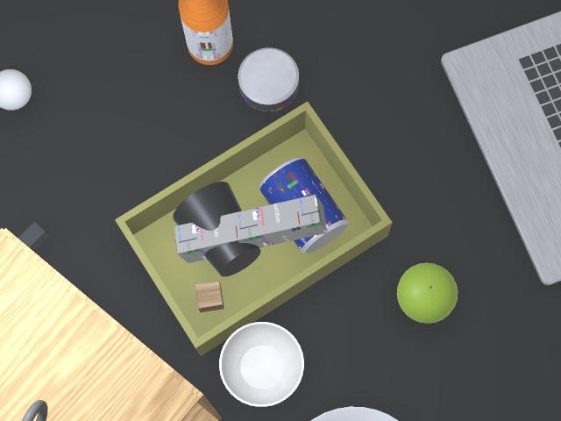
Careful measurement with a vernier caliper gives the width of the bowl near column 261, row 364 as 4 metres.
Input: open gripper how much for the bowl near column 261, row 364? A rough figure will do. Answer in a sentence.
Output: Roughly 0.1 metres. The 4 metres figure must have the wrong number or unit.
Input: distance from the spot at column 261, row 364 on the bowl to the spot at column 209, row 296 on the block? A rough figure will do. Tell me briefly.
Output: Roughly 0.1 metres.
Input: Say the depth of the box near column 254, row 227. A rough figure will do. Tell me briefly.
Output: Approximately 1.4 metres.
